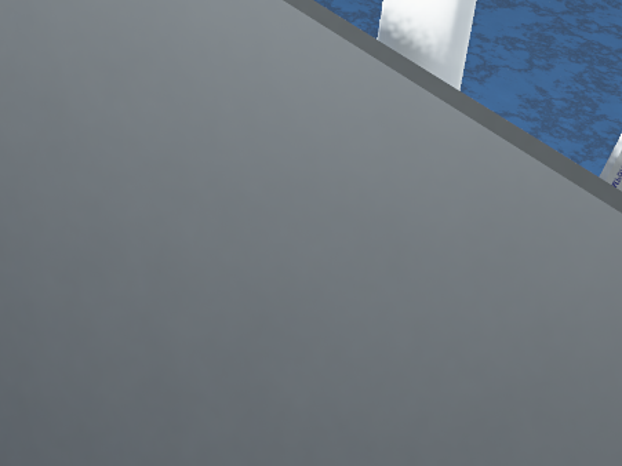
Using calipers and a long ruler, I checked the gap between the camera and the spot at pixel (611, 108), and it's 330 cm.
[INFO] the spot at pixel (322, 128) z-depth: 85 cm
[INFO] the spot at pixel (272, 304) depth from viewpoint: 91 cm
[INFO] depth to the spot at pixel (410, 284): 83 cm
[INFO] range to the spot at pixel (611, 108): 330 cm
